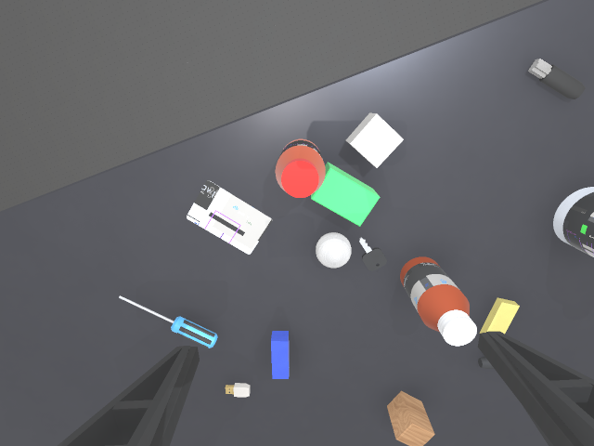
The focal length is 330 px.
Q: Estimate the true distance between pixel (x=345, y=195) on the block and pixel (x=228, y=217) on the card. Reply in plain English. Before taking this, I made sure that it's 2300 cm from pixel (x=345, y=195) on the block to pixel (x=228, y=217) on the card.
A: 2300 cm can't be right. It looks like about 13.9 cm.
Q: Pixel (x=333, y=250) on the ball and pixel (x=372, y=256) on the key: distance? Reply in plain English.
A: Roughly 6.5 cm in a straight line.
